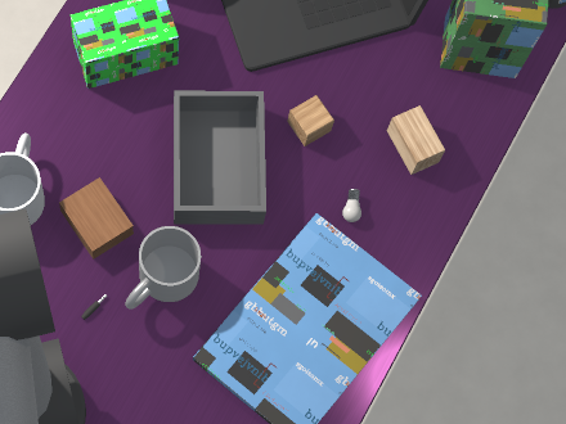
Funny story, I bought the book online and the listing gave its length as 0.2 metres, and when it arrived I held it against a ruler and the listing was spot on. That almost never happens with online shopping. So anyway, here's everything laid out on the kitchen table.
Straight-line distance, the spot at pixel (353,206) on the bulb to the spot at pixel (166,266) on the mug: 0.2 metres.
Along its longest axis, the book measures 0.2 metres.
